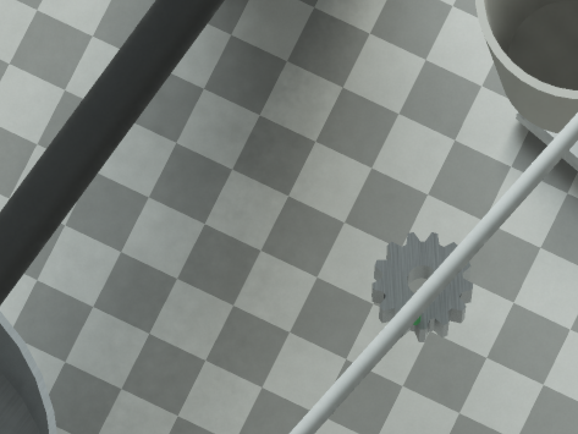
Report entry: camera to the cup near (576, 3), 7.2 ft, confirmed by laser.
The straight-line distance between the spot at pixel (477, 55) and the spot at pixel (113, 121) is 0.6 ft.
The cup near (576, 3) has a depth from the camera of 7.2 ft.
